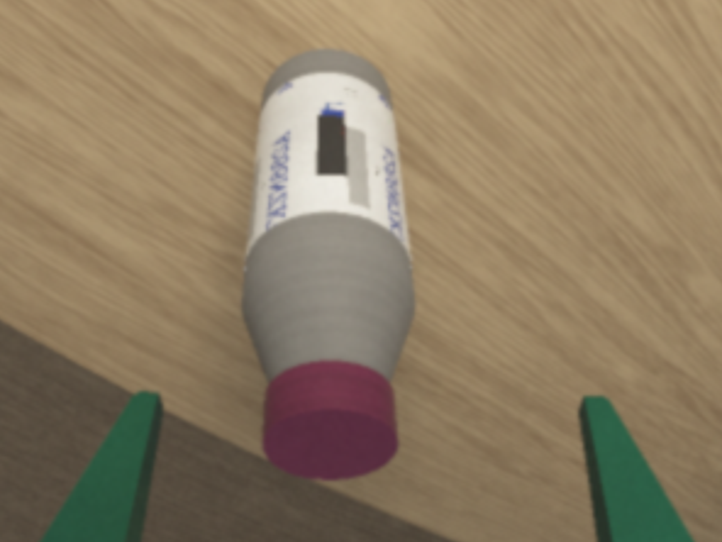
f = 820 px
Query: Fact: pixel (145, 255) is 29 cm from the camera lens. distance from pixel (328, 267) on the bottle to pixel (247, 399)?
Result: 19.6 cm
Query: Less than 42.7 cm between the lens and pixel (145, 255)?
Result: yes
